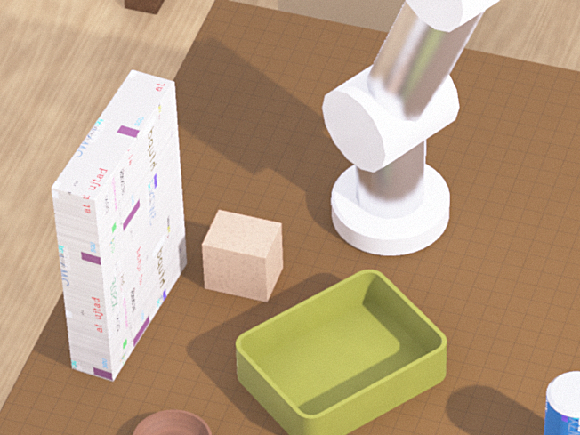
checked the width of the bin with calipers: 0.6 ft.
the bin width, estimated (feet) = 0.6
